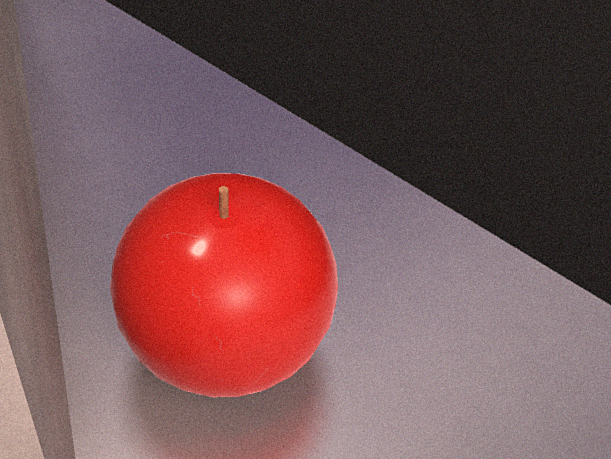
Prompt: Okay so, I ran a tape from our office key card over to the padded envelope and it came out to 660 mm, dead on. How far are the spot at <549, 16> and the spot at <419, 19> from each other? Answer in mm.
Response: 111 mm

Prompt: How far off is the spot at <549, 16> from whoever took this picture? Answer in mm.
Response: 672 mm

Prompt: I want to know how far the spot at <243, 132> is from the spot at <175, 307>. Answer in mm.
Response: 129 mm

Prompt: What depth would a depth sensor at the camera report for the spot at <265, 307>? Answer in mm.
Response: 265 mm

